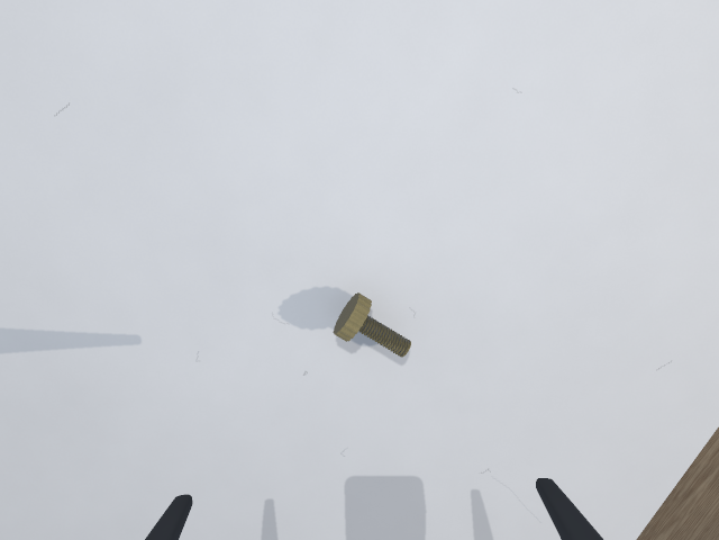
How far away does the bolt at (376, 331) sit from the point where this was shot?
The depth is 7.7 inches.
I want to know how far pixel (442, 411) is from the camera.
Close to 8.7 inches.
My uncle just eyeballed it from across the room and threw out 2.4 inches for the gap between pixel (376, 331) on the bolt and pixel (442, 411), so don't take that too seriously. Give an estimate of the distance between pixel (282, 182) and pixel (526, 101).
About 3.8 inches, straight-line.
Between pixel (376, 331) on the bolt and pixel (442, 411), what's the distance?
Roughly 2.2 inches in a straight line.
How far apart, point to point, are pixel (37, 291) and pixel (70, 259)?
0.8 inches or so.
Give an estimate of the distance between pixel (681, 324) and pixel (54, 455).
My estimate is 11.1 inches.
